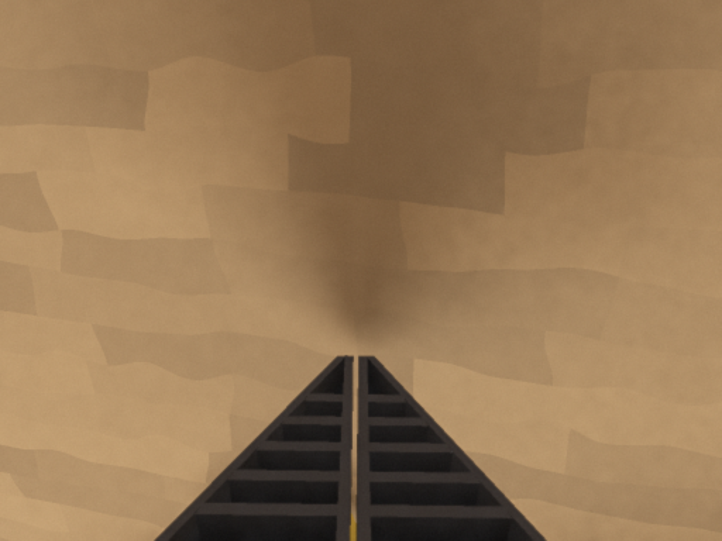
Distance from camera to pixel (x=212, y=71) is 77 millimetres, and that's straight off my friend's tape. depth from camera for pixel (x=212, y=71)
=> 77 millimetres
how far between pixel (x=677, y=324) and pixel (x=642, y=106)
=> About 31 millimetres
